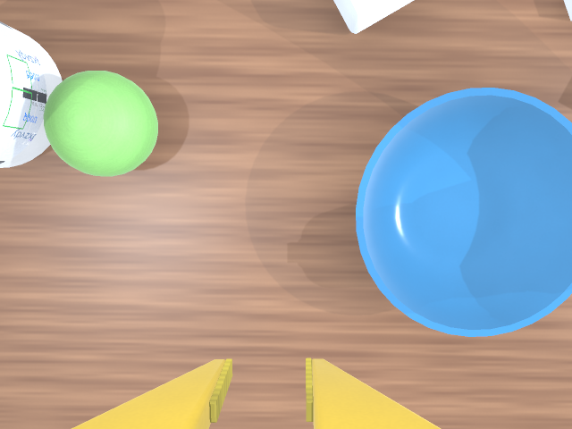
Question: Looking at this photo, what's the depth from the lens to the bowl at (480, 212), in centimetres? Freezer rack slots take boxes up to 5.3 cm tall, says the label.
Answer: About 19.9 cm from the camera.

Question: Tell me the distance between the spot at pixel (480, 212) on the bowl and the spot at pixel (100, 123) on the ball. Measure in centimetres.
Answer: I get 16.6 cm.

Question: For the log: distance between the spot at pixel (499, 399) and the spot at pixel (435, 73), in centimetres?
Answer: Roughly 16.1 cm in a straight line.

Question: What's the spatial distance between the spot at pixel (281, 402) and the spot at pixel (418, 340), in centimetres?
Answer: They're about 7.4 cm apart.

